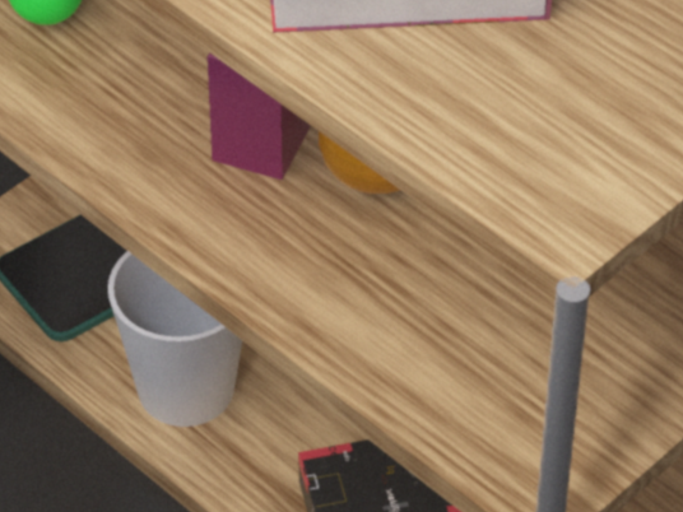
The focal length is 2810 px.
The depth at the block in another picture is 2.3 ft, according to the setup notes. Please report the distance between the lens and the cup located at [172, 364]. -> Roughly 5.1 ft.
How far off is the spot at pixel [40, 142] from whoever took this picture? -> About 4.9 ft.
